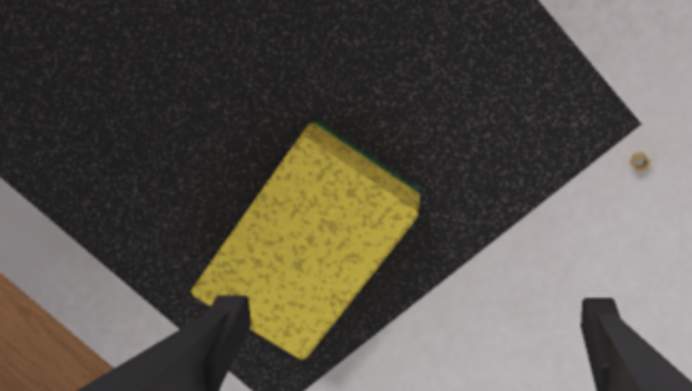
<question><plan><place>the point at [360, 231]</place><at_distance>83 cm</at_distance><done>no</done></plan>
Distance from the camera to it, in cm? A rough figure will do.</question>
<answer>38 cm</answer>
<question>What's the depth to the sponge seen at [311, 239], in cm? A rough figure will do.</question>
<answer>39 cm</answer>
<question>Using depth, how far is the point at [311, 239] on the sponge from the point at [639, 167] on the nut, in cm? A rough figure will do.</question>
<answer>18 cm</answer>
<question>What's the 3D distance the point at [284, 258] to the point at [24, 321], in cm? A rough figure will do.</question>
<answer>132 cm</answer>
